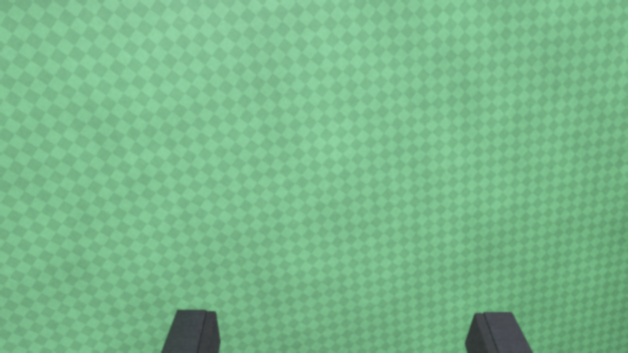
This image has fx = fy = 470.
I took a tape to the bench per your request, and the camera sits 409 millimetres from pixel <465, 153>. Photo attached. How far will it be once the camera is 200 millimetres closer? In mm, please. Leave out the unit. 209
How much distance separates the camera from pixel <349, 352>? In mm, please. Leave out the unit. 449
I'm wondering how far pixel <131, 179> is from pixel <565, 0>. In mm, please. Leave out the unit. 373
